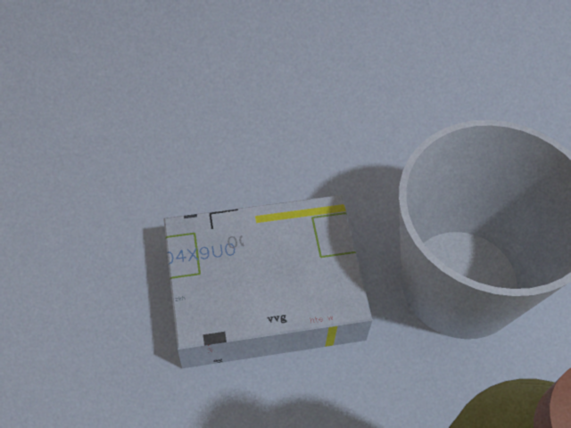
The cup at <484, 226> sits 16 inches from the camera.
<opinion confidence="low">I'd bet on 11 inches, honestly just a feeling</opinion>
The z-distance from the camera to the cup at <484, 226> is 16 inches.
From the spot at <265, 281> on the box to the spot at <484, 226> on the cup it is 5 inches.
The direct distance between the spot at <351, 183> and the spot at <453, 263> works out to 3 inches.
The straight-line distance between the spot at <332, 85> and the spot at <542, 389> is 11 inches.
